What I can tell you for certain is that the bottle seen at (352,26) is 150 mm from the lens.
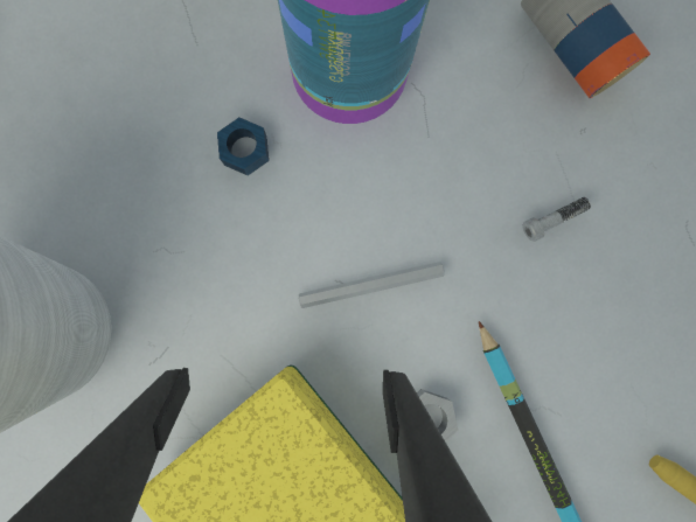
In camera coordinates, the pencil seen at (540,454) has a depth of 203 mm.
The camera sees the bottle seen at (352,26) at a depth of 150 mm.
